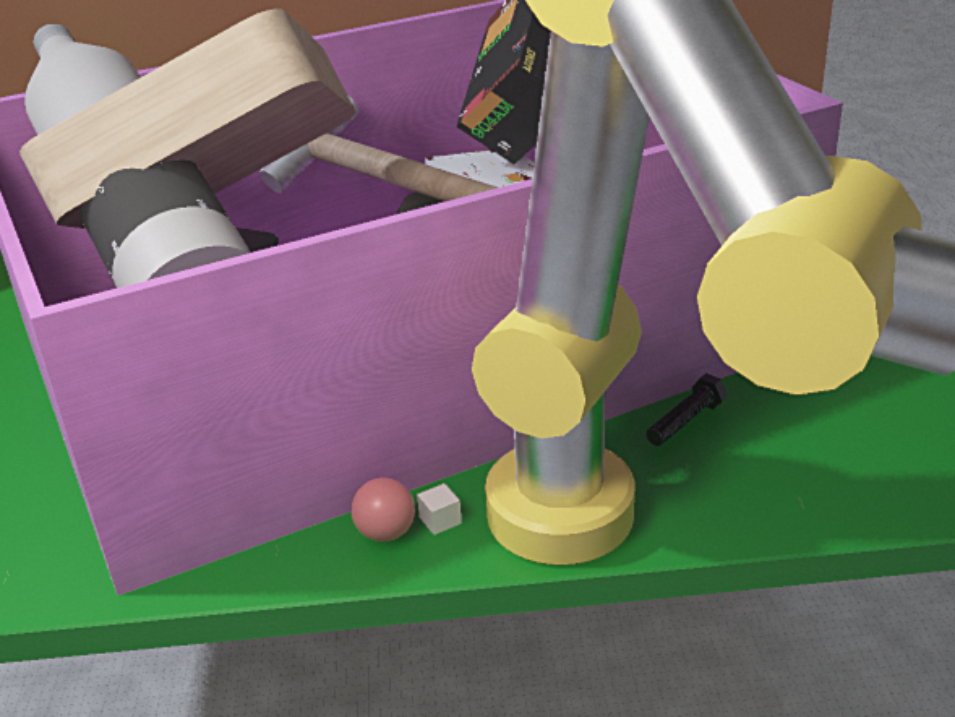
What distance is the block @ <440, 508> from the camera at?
roughly 0.796 m
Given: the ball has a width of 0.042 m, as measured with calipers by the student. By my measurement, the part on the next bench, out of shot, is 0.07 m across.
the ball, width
0.042 m
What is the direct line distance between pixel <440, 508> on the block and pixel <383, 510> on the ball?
roughly 0.043 m
